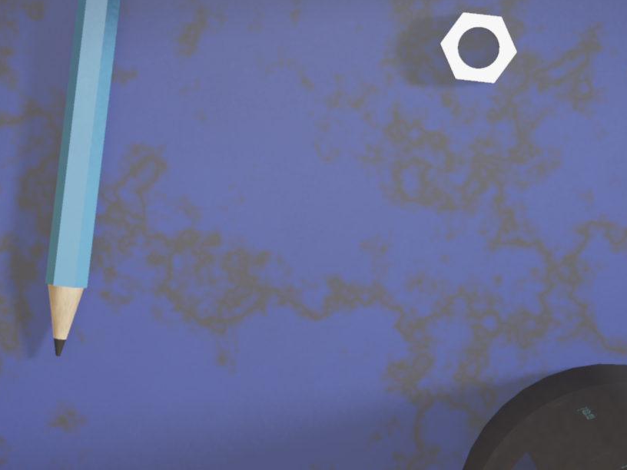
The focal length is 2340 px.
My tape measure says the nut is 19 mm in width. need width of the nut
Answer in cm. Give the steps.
Physical span ≈ 1.9 cm (given)
Answer: 1.9 cm
